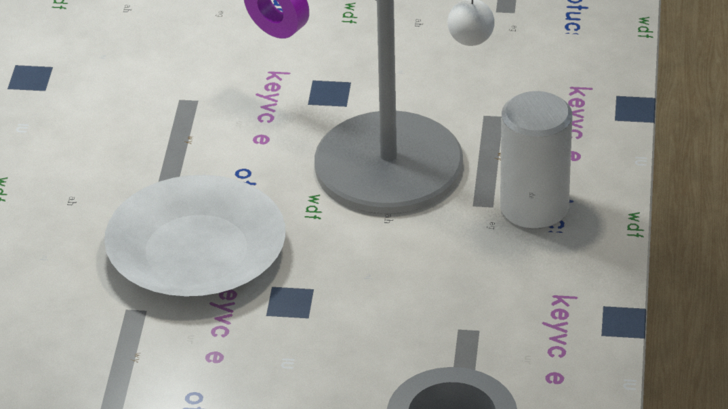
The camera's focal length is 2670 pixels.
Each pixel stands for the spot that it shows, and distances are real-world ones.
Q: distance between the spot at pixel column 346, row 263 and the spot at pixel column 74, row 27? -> About 0.47 metres
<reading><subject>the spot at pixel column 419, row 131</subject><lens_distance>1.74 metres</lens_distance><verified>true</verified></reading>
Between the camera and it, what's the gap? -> 1.74 metres
